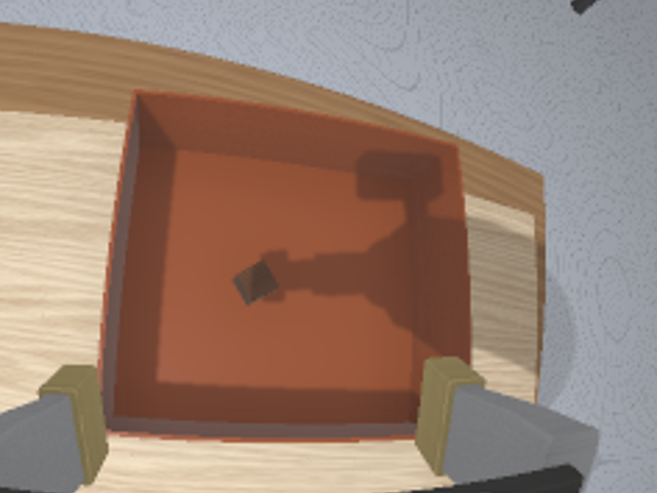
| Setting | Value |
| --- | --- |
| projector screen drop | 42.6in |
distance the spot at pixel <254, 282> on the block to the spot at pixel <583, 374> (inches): 54.5
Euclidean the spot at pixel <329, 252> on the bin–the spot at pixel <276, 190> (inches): 2.5
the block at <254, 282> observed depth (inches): 12.7
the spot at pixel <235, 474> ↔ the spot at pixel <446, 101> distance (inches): 51.5
